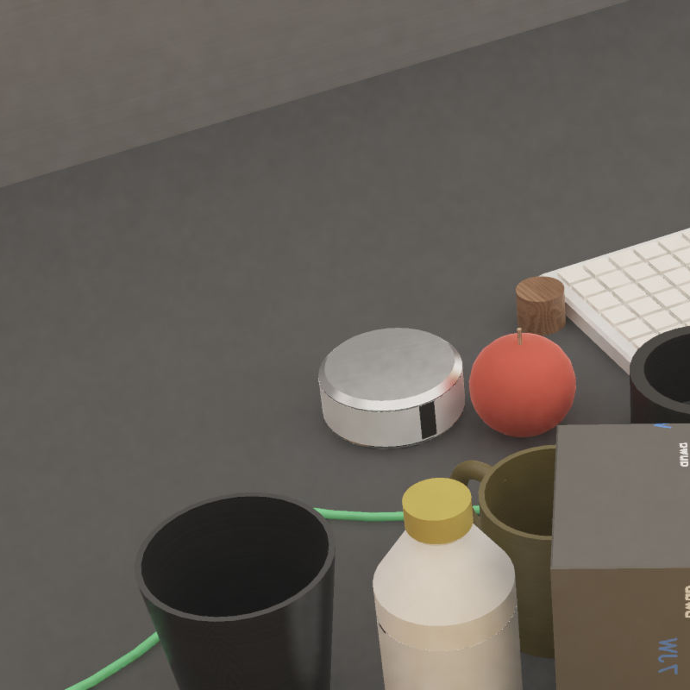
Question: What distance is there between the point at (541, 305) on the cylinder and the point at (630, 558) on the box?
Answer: approx. 42.6 centimeters

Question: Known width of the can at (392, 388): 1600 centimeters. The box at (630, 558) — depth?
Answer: approx. 75.8 centimeters

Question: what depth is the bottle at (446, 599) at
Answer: approx. 80.4 centimeters

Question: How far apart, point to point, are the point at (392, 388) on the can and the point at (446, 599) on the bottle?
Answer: approx. 28.7 centimeters

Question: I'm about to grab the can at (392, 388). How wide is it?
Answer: I think there's been a mix-up: it looks like 8.3 centimeters, not 1600 centimeters.

